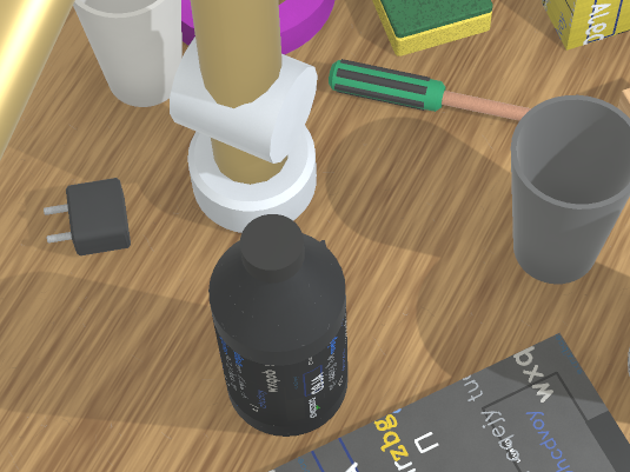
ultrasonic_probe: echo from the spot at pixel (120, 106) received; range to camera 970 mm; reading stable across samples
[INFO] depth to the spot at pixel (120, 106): 970 mm
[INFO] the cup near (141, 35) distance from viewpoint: 893 mm
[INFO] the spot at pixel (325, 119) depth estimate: 961 mm
